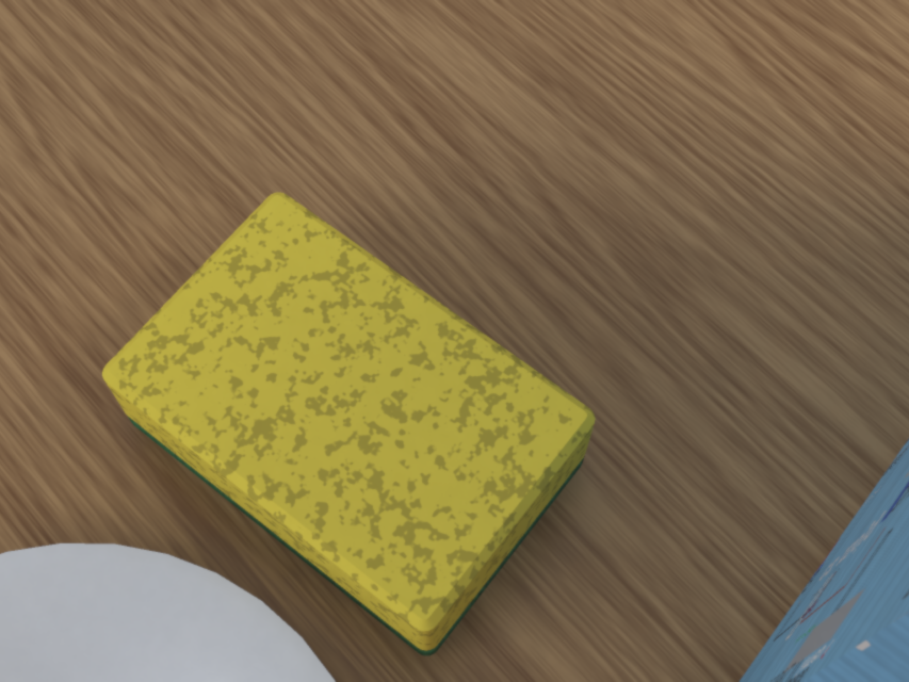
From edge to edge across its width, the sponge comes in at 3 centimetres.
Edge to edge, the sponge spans 3 centimetres.
